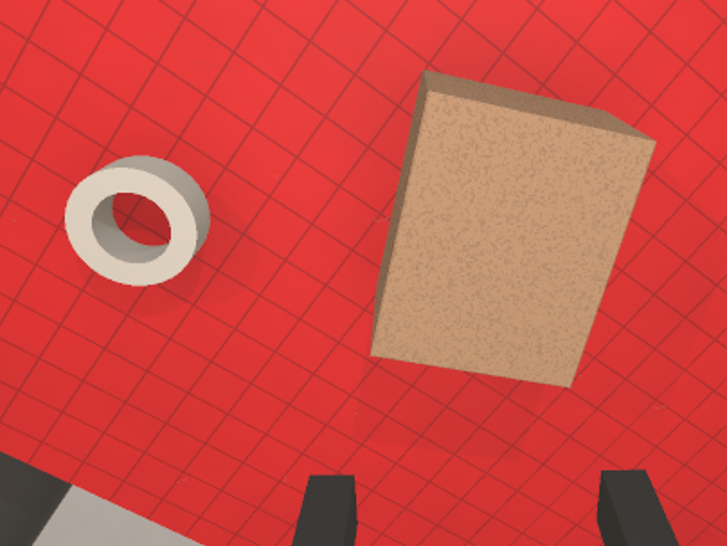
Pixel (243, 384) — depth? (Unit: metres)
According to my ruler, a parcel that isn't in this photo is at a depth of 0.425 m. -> 0.325
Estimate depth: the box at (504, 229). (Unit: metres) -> 0.216
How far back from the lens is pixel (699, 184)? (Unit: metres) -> 0.265
